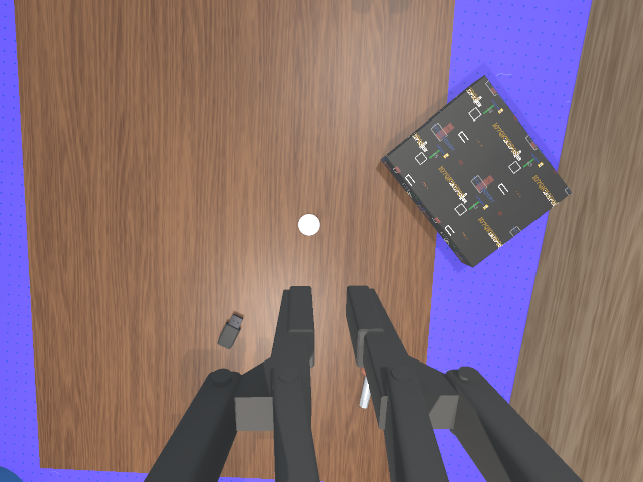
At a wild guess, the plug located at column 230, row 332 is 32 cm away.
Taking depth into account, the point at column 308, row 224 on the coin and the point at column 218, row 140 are 12.6 cm apart.
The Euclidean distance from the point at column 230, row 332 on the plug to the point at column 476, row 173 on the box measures 29.2 cm.
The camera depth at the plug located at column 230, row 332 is 40 cm.
